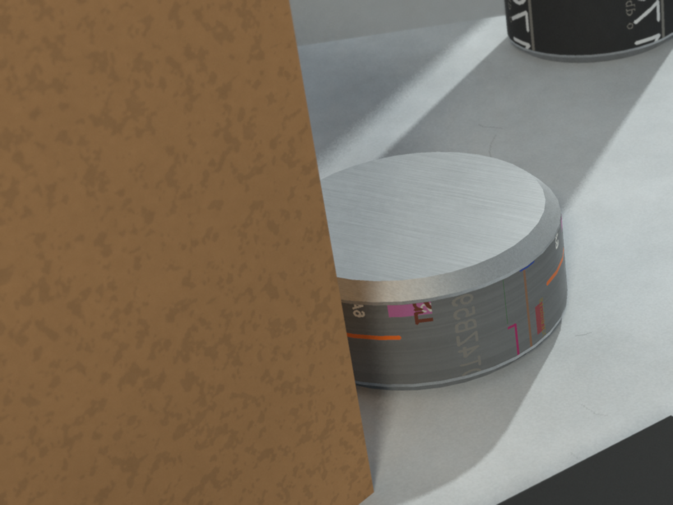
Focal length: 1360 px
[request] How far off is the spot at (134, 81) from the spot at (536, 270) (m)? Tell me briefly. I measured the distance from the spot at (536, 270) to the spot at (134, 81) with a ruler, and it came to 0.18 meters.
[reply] 0.18 m
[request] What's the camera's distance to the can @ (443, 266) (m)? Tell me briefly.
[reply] Depth: 0.43 m.
